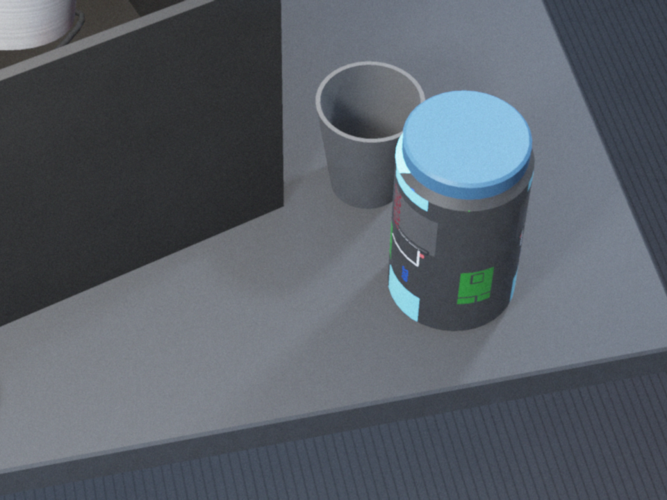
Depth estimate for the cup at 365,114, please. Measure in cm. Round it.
121
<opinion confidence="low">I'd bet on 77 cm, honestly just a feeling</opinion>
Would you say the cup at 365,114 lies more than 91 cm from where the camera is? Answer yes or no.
yes
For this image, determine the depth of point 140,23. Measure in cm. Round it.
100
